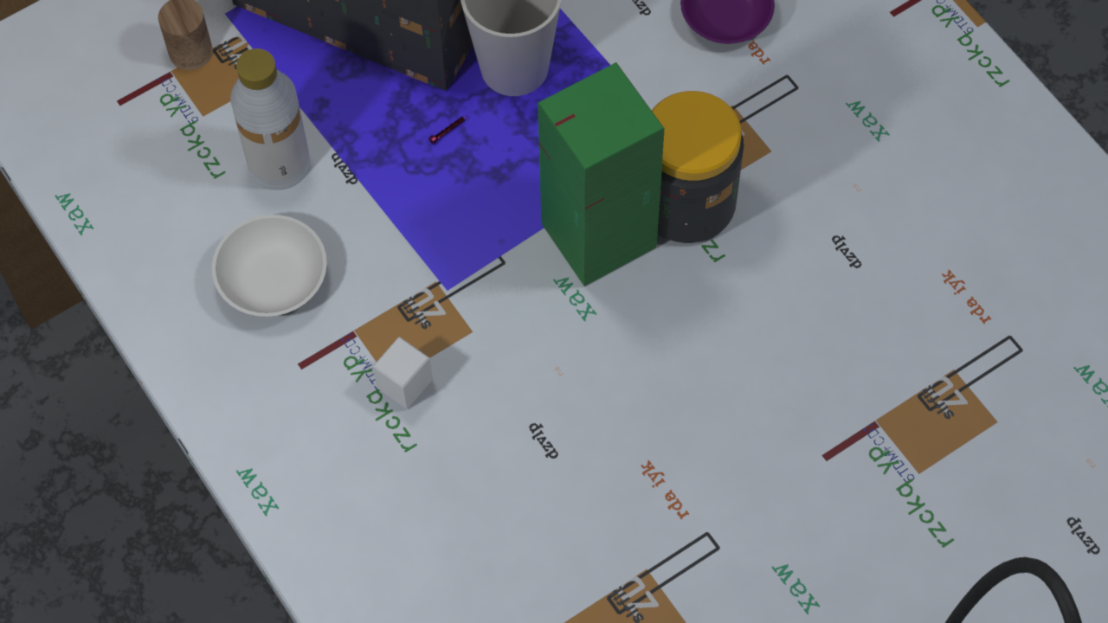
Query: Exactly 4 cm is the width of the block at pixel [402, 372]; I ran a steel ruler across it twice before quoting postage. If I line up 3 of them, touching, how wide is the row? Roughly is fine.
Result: 12 cm
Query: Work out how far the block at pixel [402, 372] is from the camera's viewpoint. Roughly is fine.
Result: about 157 cm
